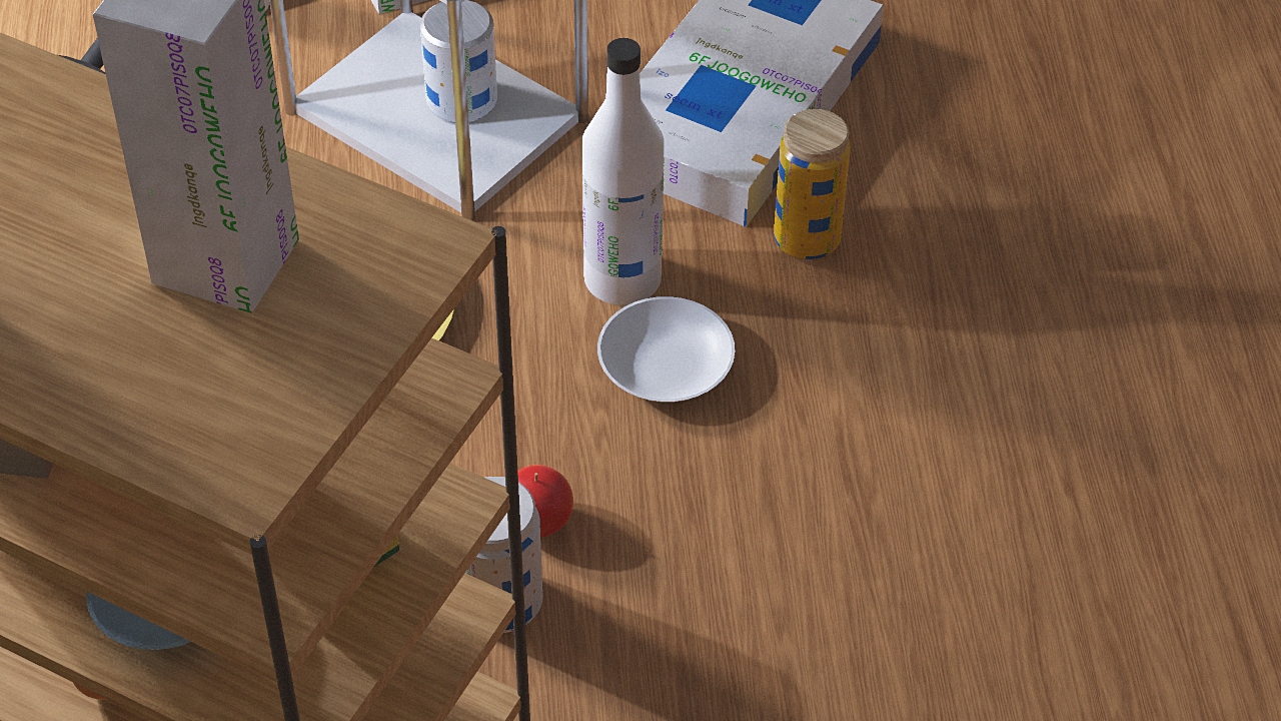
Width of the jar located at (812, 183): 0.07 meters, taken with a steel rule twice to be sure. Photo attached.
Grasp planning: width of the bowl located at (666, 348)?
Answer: 0.14 meters wide.
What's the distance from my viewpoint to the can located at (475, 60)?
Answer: The depth is 2.56 meters.
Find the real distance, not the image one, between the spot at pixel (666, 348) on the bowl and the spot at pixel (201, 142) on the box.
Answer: Straight line: 1.07 meters.
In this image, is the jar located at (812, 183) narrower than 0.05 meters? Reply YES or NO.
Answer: NO
